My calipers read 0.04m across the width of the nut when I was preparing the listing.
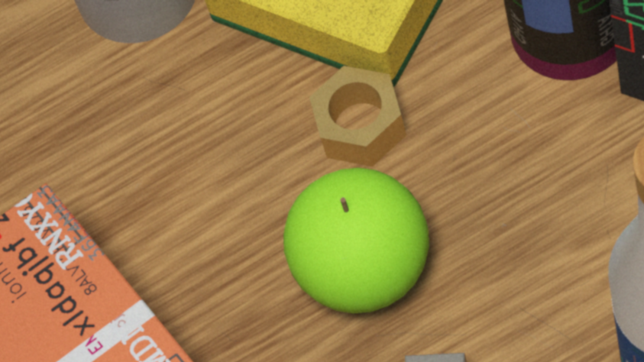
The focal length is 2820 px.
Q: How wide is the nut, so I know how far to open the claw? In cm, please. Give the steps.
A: Physical size = 4.0 cm, as given
So the width is 4.0 cm.
